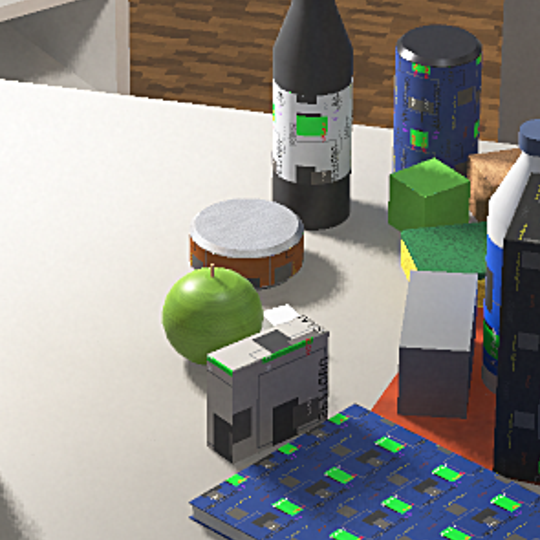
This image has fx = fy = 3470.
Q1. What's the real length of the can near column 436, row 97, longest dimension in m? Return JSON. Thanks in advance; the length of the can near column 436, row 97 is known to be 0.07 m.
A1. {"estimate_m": 0.07}

